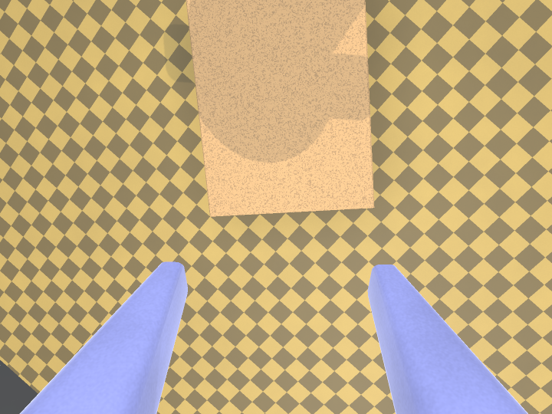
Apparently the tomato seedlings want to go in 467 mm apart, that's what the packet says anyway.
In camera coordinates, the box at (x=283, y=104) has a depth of 244 mm.
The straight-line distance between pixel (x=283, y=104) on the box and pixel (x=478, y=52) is 135 mm.
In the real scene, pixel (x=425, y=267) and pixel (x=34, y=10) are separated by 356 mm, point to point.
